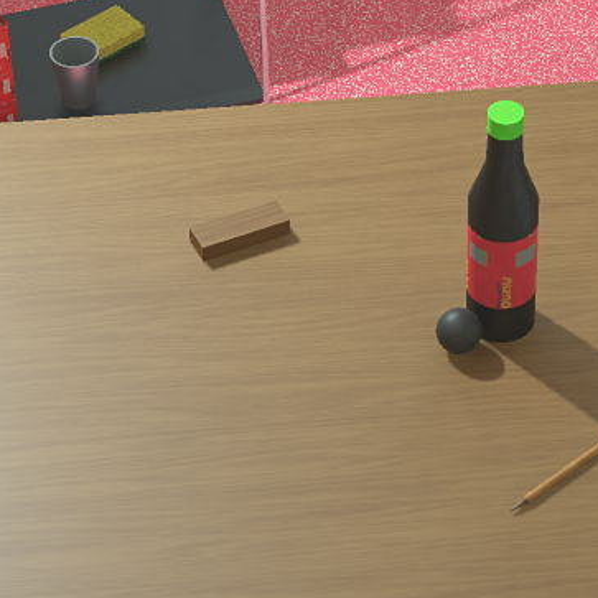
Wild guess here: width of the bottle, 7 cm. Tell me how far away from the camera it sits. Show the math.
True span ≈ 5.8 cm
Edge pixels: (468, 221), (537, 221)
Apparent span = 537 − 468 = 69 px
Focal length ≈ 3320 px
Depth = focal length × true span / apparent span = 3320 × 5.8 / 69 = 279.1 cm
